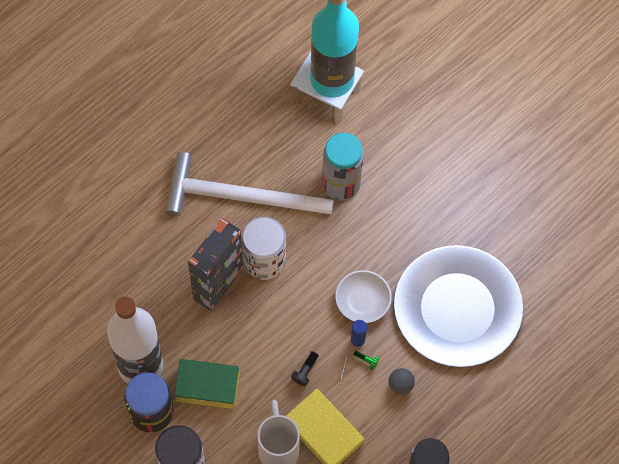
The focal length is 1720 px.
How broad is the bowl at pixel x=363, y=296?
Around 0.09 m
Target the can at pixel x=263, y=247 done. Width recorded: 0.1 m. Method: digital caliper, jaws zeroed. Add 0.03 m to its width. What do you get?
0.13 m
